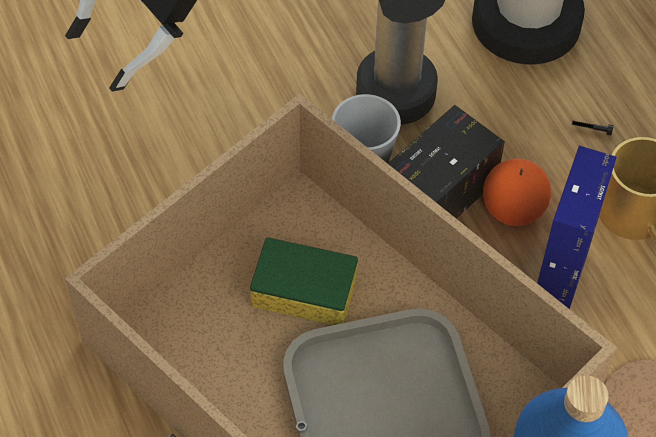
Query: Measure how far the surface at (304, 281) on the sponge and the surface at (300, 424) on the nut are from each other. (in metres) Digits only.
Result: 0.14
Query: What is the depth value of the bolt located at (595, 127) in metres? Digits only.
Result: 1.6
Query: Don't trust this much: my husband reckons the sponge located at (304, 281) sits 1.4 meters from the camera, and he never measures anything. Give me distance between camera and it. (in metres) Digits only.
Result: 1.46
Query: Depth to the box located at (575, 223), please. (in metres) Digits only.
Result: 1.34
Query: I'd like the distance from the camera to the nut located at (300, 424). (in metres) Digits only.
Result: 1.39
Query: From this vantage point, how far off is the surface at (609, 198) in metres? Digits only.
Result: 1.51
